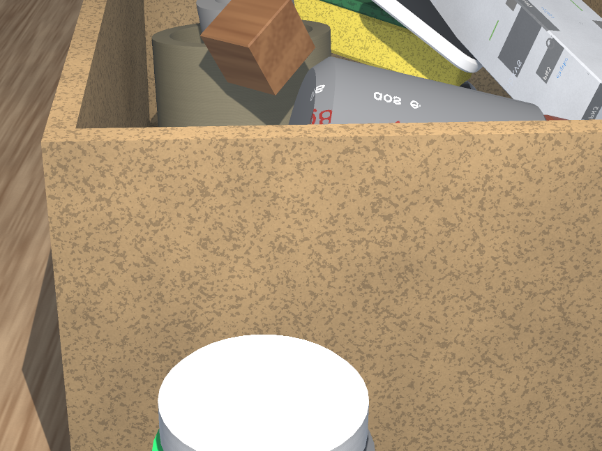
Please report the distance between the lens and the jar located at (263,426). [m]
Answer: 0.308
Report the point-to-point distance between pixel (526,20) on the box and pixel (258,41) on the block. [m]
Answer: 0.13
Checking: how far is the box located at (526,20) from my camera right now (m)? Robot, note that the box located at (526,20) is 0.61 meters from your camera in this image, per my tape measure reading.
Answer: 0.61
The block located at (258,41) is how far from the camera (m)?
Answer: 0.579
